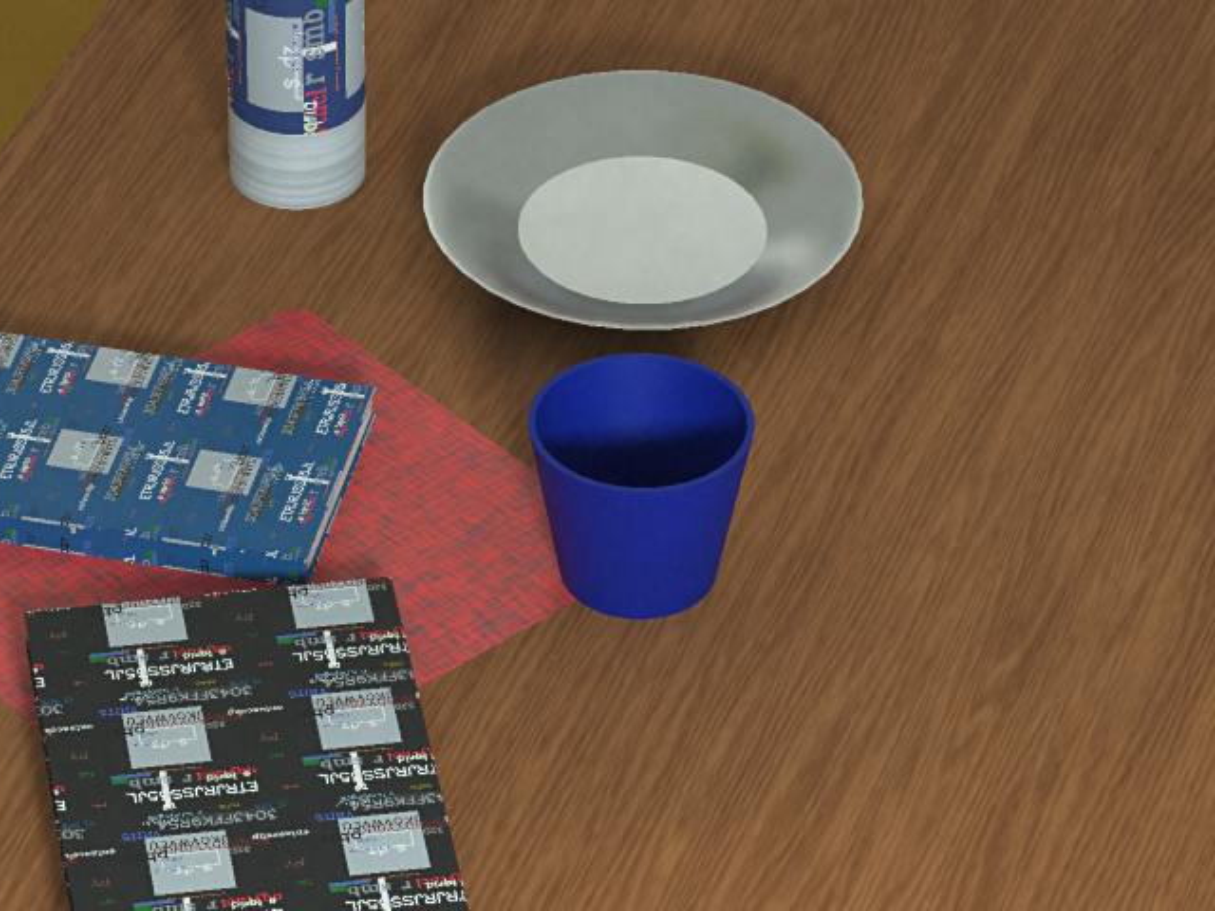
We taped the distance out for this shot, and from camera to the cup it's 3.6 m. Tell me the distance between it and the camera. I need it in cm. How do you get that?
Distance = 360.0 cm (your figure)
There's nothing to calculate: the depth is 360.0 cm.
